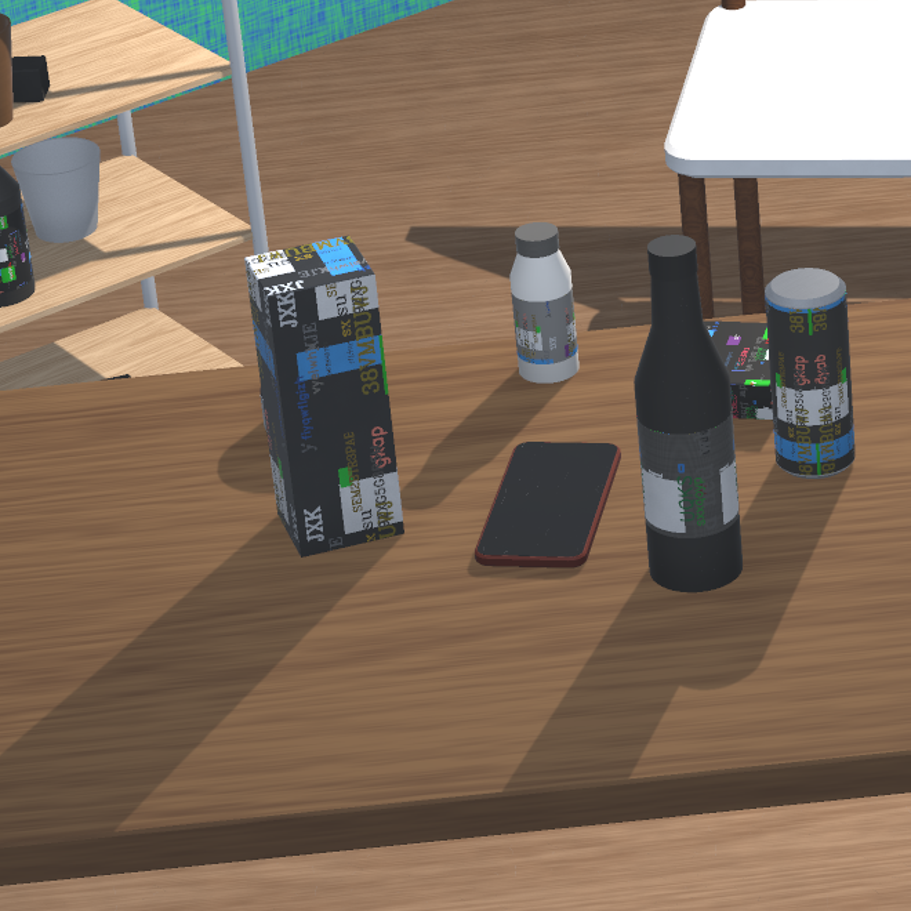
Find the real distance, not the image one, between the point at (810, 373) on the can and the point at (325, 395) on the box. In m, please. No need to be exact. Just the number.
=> 0.3
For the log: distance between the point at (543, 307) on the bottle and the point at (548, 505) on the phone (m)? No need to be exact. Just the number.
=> 0.2
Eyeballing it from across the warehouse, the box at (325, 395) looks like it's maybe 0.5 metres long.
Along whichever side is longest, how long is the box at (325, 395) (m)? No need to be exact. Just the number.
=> 0.2
